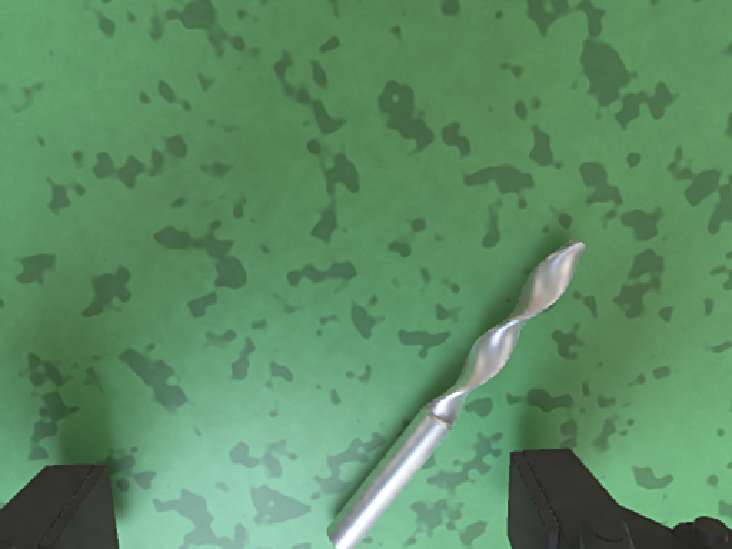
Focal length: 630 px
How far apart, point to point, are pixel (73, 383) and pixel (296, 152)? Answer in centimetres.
Around 6 cm, point to point.

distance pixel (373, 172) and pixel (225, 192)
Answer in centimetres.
Close to 2.6 cm.

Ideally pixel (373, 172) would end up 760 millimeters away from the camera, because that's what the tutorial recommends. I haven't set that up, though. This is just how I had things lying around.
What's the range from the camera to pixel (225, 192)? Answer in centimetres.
11 cm, roughly.

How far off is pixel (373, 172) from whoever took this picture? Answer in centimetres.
Somewhere near 11.1 cm.

